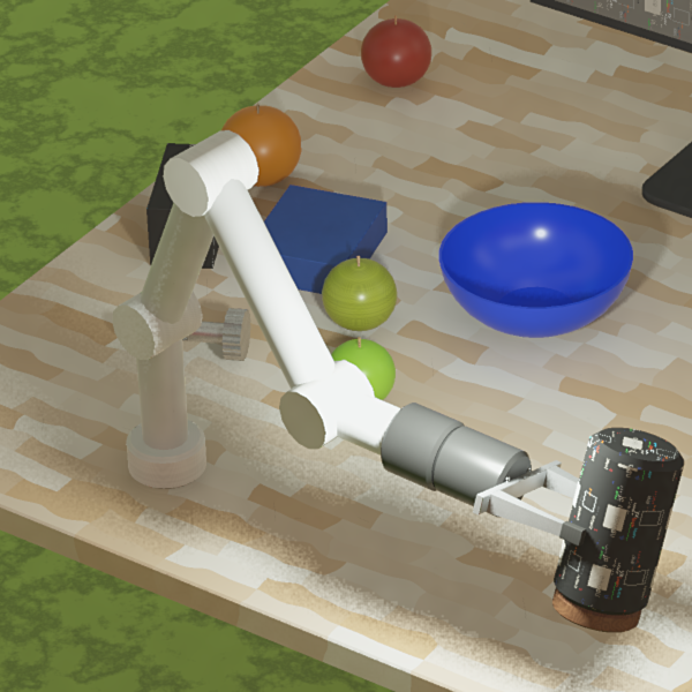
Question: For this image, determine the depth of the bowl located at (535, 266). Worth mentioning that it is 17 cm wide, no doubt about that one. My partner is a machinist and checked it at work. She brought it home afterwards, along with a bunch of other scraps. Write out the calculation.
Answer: Actual size ≈ 17.0 cm (from the question)
Endpoints: (442, 269), (630, 269)
Size in pixels = 630 - 442 = 188 px
Focal length ≈ 3650 px
Depth = focal length · actual size / size in pixels = 3650 · 17.0 / 188 = 330.1 cm
